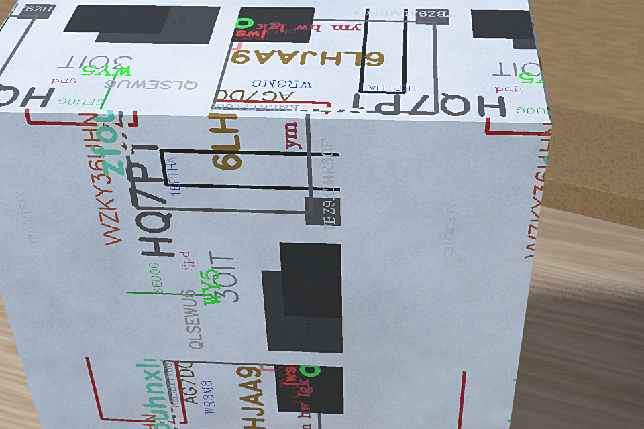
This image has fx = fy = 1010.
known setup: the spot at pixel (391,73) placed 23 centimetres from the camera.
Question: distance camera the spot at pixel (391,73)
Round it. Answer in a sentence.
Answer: You said it's 23 centimetres.

